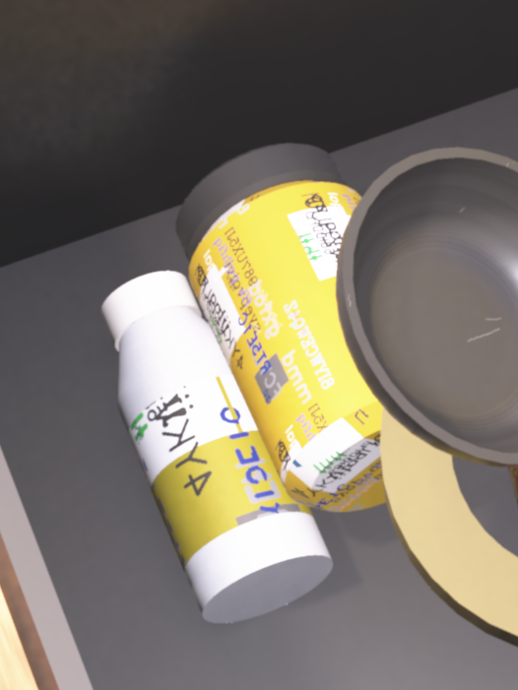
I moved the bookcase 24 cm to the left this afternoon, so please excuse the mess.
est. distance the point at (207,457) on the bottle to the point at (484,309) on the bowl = 11.4 cm
